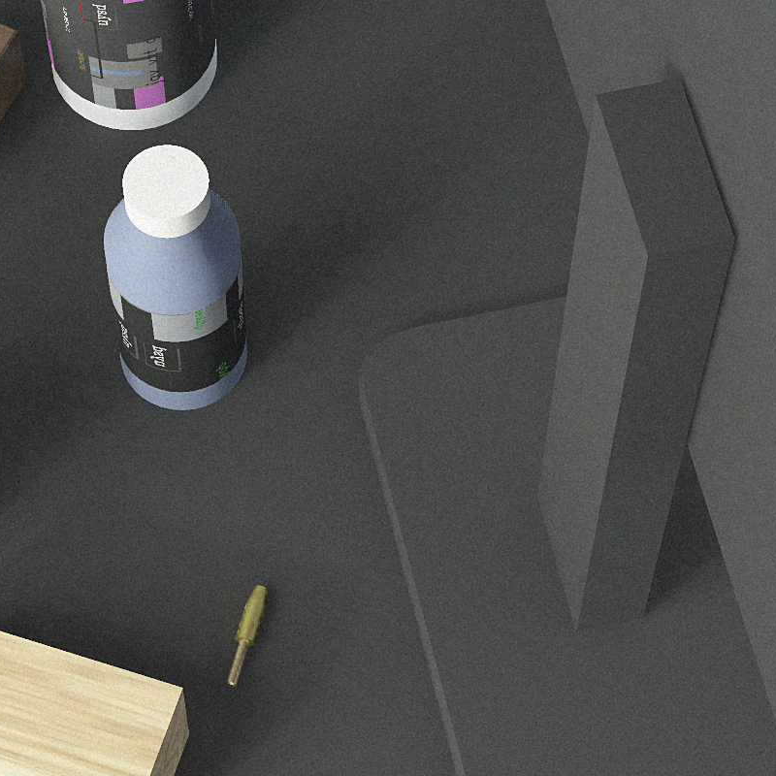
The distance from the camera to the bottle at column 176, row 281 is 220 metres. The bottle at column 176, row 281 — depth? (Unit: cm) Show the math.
220 metres can't be right, so I'll go by the picture.
True span ≈ 4.7 cm
Endpoints: (110, 283), (241, 271)
Span in the image = sqrt((241 - 110)^2 + (283 - 271)^2) = 132 px
Focal length ≈ 2820 px
Distance = focal length * true span / span in the image = 2820 * 4.7 / 132 = 100.4 cm
